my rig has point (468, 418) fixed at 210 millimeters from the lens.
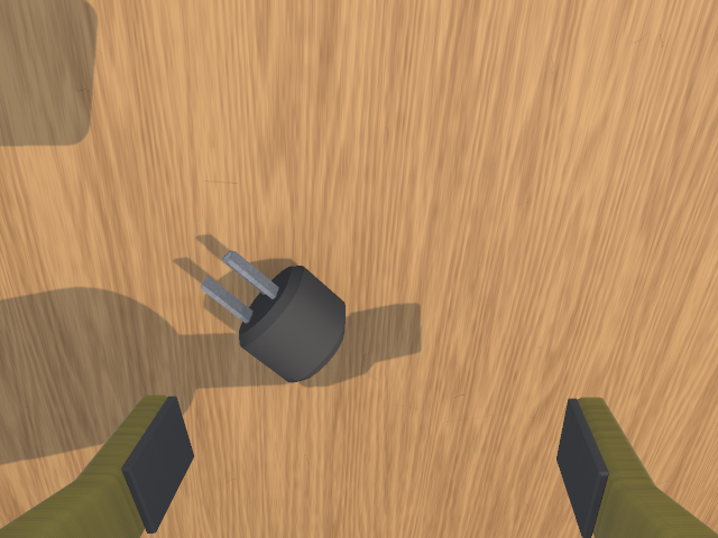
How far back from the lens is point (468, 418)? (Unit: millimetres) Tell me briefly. You said it's 210 millimeters.
